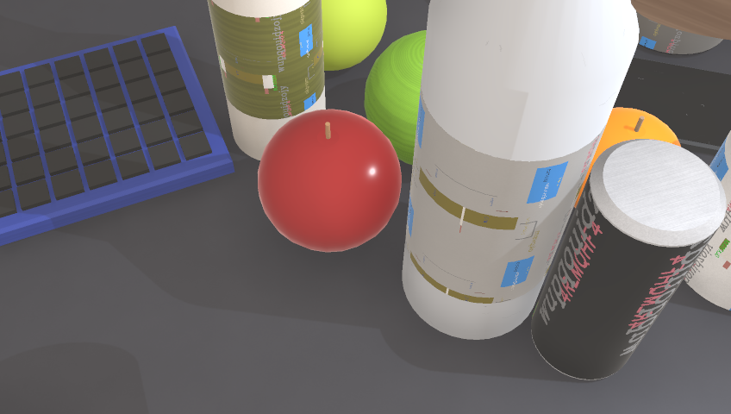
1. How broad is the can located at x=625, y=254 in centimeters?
Approximately 5.2 cm
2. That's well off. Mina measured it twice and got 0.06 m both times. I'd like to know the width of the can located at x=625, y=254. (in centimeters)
6 cm
